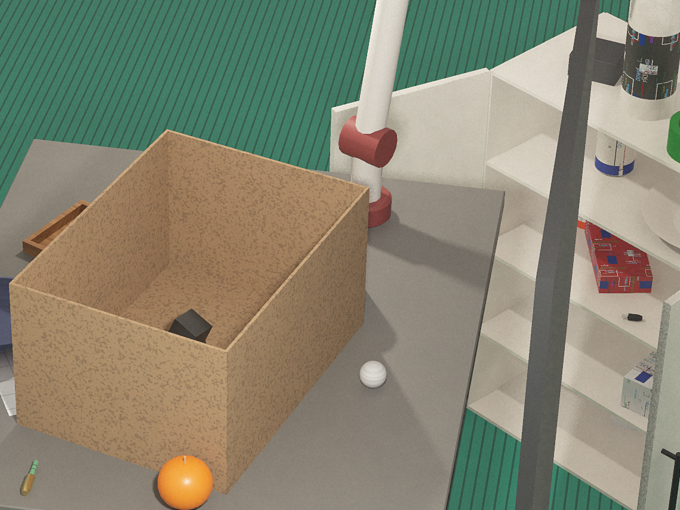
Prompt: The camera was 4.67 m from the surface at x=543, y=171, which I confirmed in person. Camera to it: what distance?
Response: It's 4.67 m.

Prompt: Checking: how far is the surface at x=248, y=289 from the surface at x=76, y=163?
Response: 0.45 m

